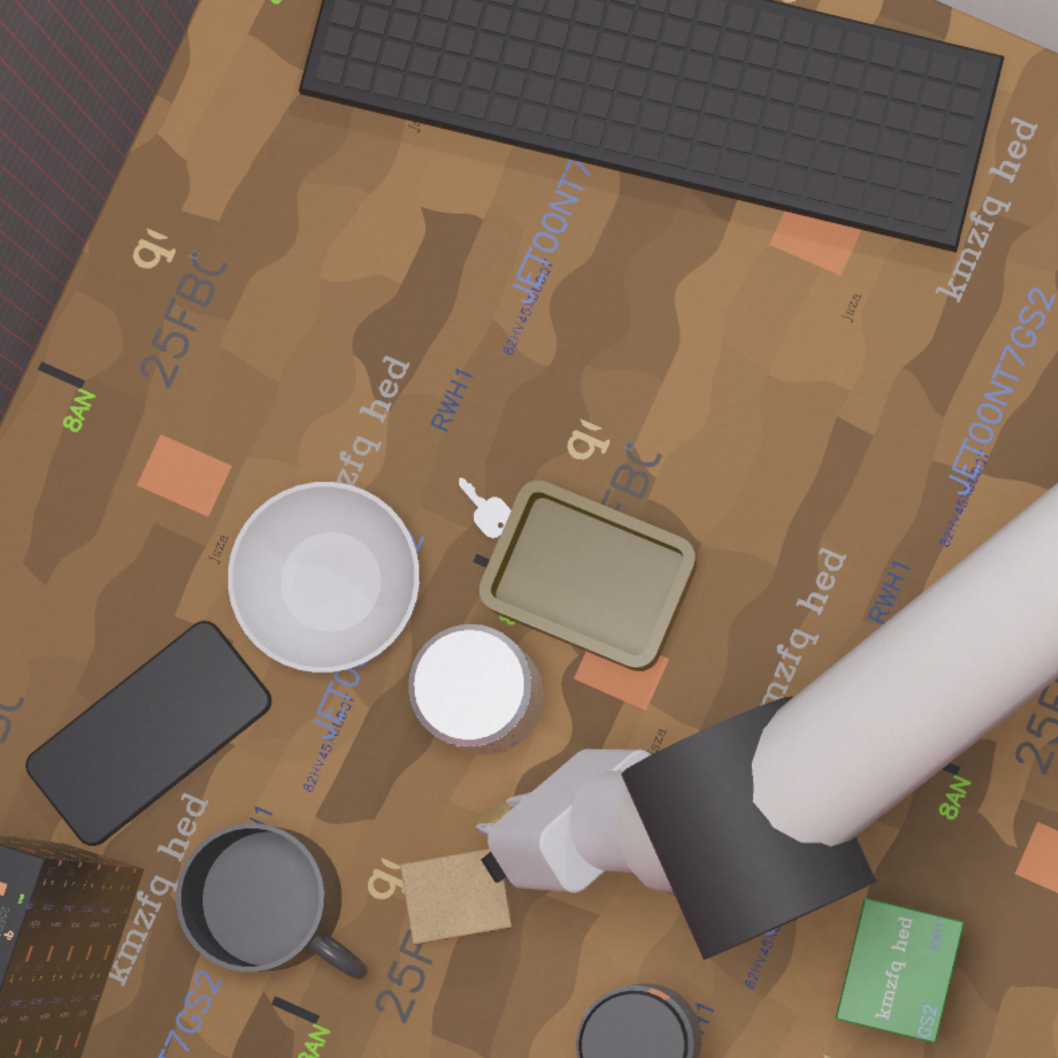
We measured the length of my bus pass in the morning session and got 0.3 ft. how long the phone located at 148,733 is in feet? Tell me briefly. About 0.5 ft, I think.
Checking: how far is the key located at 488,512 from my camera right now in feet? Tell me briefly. The camera is 7.9 ft from the key located at 488,512.
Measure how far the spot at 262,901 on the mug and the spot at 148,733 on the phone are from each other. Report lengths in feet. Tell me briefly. That's roughly 0.4 ft.
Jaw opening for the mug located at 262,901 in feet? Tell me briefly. Somewhere near 0.3 ft.
